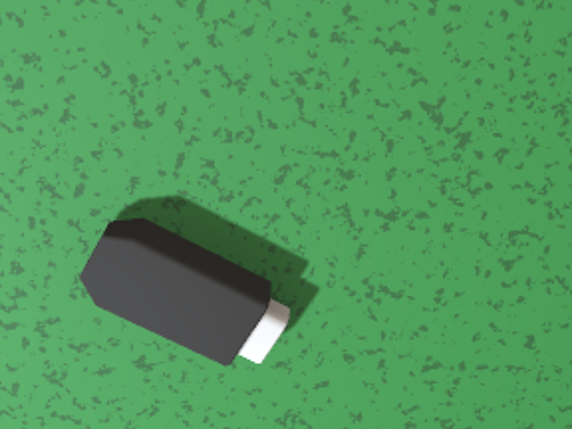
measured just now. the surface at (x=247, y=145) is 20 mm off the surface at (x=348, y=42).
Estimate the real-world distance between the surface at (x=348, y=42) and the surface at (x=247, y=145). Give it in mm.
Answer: 20 mm
